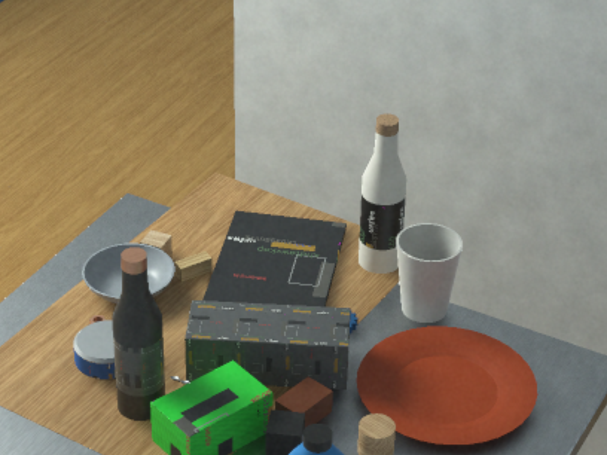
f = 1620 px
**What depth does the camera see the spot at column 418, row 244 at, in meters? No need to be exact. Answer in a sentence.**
The camera is separated from the spot at column 418, row 244 by 2.2 metres.

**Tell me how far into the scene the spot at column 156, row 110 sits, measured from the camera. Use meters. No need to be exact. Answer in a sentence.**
Relative to the camera, the spot at column 156, row 110 sits at a depth of 4.2 metres.

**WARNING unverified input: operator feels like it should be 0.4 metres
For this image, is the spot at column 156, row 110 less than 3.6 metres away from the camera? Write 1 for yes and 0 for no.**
0

